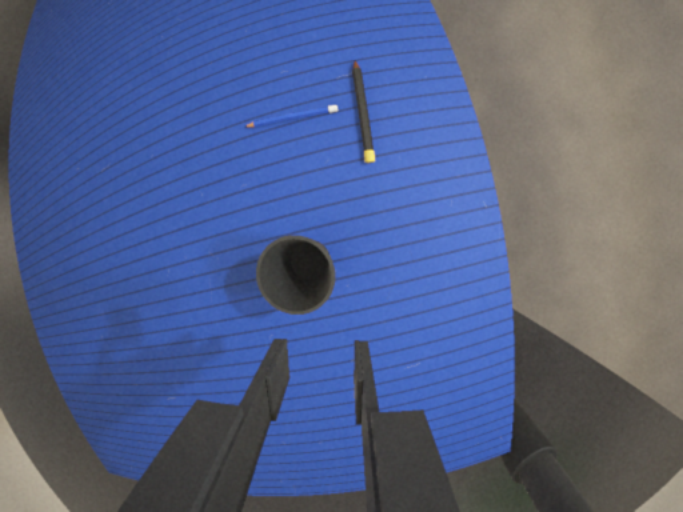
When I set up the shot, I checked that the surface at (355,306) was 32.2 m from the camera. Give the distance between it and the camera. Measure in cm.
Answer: About 32.2 cm, going by the photo. Is 32.2 m a typo?
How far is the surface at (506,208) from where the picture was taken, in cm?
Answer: Somewhere near 80.6 cm.
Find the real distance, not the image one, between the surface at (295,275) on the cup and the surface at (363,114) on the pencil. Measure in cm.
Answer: That's roughly 18.5 cm.
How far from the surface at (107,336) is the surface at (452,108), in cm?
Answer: 56.5 cm
